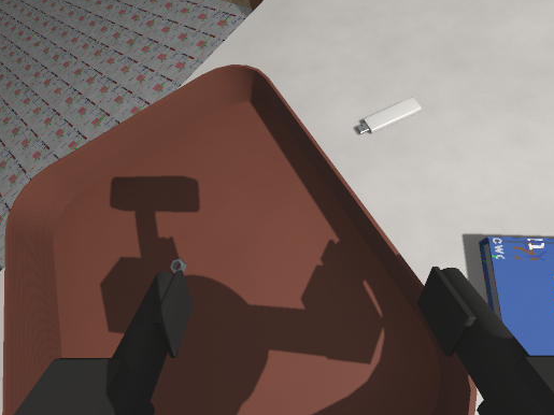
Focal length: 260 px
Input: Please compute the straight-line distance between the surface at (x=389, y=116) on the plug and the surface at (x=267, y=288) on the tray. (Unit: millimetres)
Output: 158 mm
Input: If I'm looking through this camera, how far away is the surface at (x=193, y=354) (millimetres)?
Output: 167 mm
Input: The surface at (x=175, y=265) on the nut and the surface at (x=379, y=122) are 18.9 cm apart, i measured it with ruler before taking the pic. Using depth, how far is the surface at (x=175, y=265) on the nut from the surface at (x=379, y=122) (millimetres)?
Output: 189 mm
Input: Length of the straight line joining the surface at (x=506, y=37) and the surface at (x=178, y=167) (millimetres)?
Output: 286 mm
